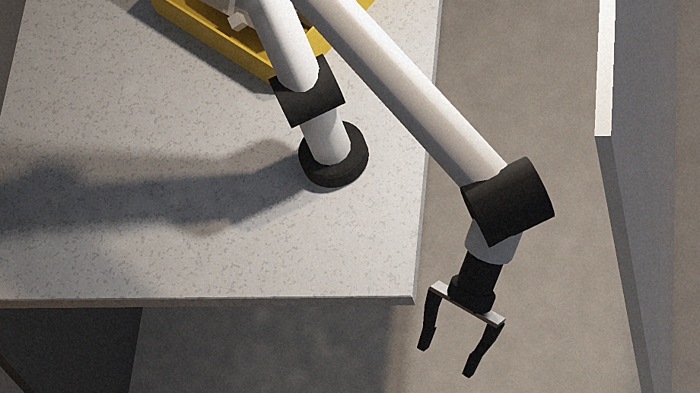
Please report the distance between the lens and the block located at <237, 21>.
2.9m

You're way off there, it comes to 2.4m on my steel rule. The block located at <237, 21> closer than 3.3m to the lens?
Yes

